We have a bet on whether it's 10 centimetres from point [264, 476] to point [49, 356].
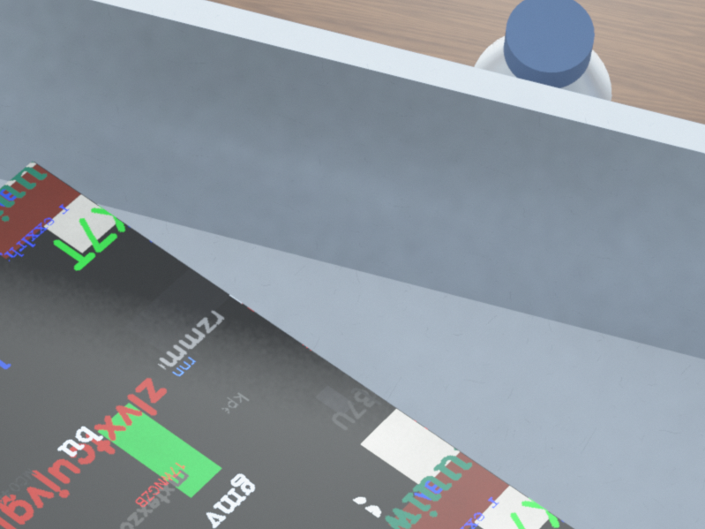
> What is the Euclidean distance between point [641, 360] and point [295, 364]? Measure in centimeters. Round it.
19 centimetres
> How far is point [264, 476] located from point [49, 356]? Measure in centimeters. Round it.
8 centimetres
